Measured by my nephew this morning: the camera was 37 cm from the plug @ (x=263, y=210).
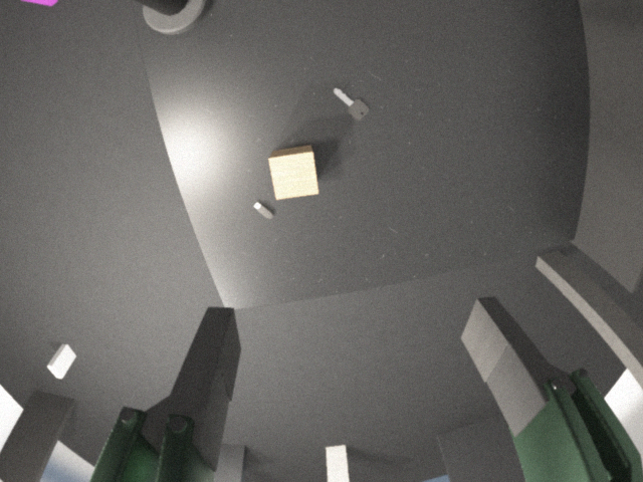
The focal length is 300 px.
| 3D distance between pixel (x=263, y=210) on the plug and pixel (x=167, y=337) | 123.2 cm |
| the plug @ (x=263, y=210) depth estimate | 37 cm |
